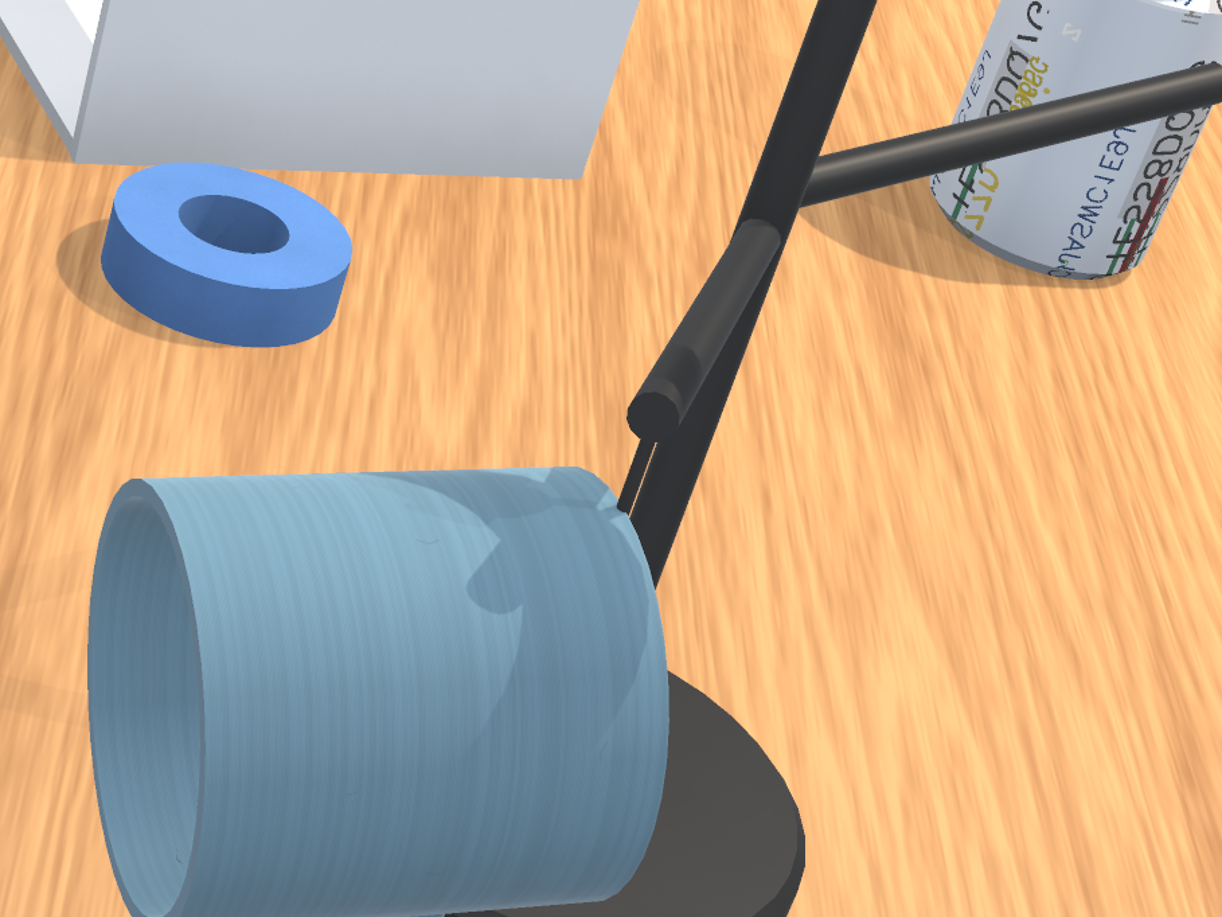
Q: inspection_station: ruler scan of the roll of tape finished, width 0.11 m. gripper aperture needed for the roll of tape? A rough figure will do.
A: 0.11 m
